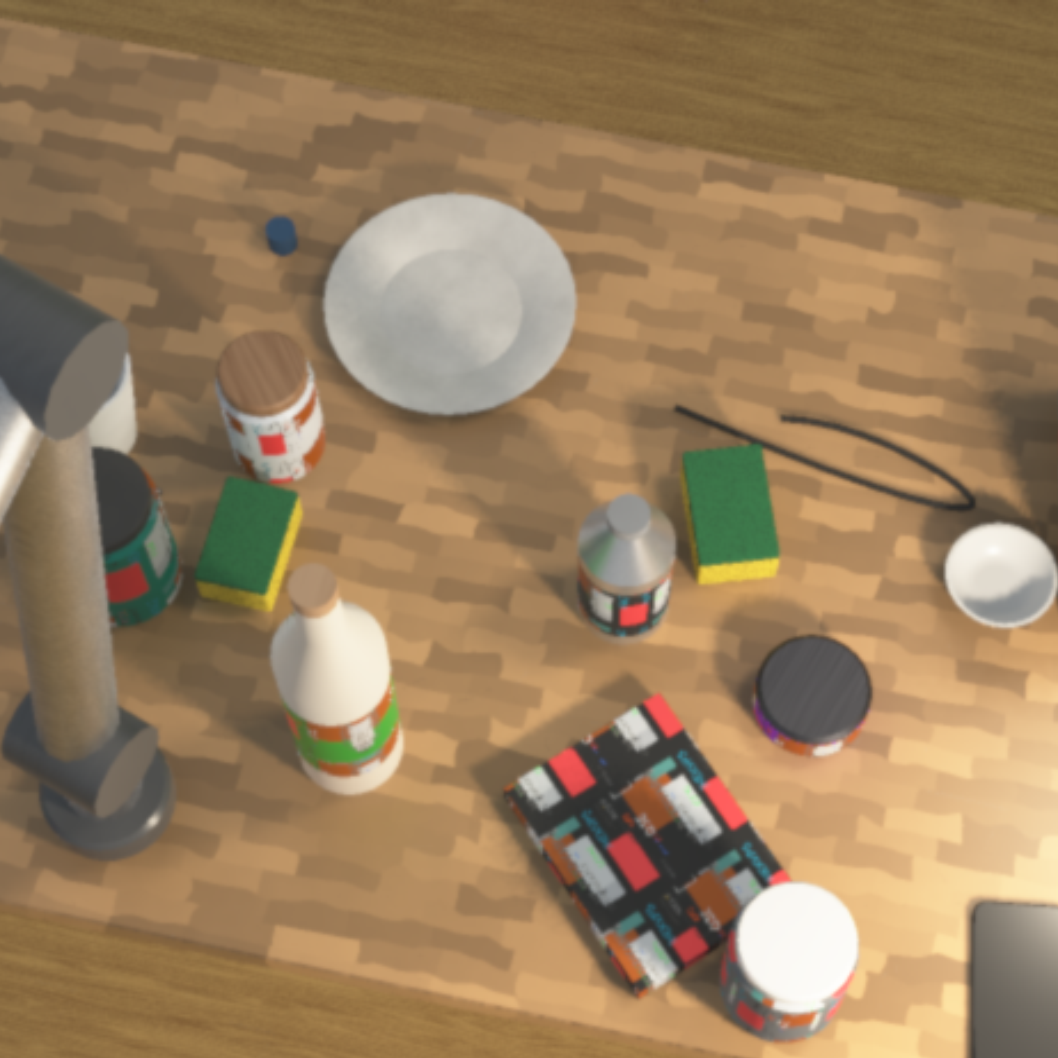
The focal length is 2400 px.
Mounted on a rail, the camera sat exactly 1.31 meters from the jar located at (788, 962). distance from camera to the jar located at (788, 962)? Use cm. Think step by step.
Depth = 131.0 cm (given)
So the depth is 131.0 cm.
